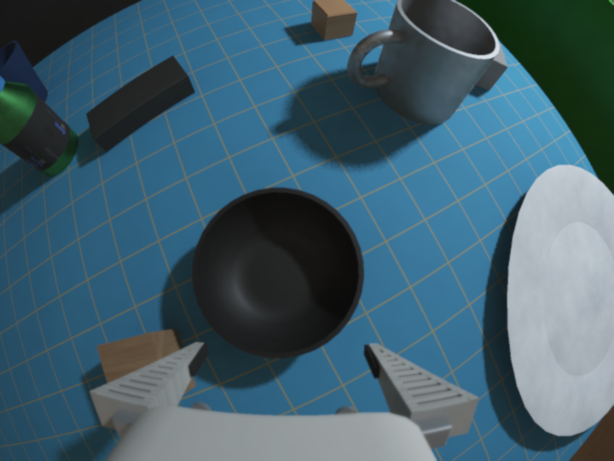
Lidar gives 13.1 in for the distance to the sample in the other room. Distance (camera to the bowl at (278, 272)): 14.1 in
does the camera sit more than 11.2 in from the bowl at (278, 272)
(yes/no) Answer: Yes.
